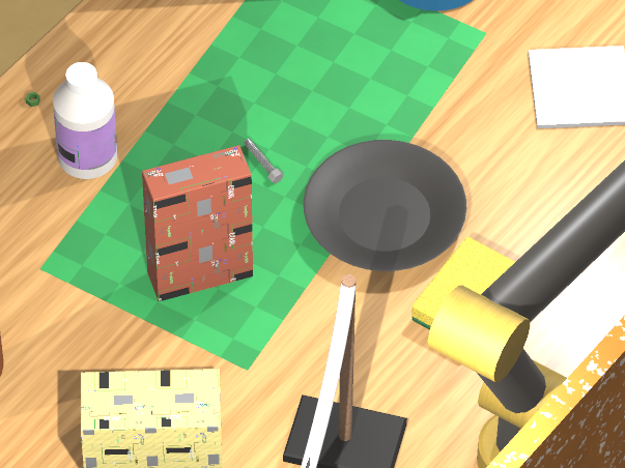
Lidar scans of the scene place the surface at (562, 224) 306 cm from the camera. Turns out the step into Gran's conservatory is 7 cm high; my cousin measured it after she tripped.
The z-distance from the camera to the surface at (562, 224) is 306 cm.
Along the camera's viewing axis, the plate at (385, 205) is 344 cm out.
